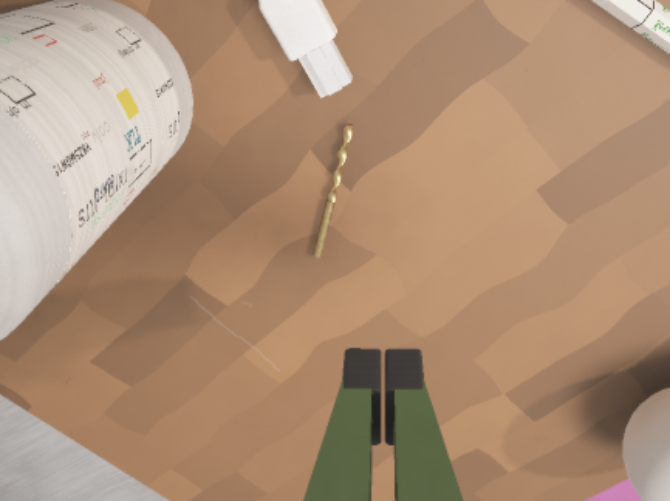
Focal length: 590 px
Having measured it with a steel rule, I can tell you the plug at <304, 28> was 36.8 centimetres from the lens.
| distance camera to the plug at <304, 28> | 36.8 centimetres. |
